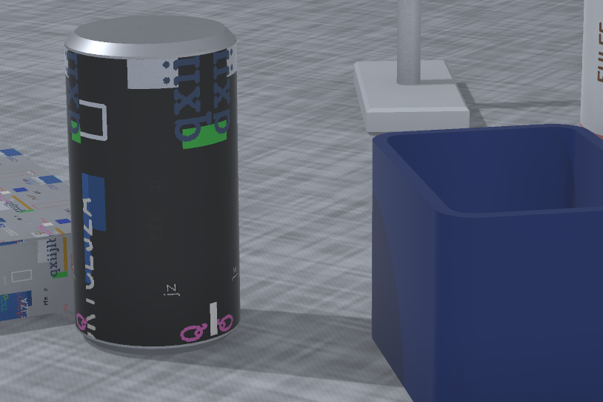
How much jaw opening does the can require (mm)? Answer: 65
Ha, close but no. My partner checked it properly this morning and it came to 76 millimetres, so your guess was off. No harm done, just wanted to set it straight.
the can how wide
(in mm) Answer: 76
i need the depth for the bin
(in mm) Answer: 783
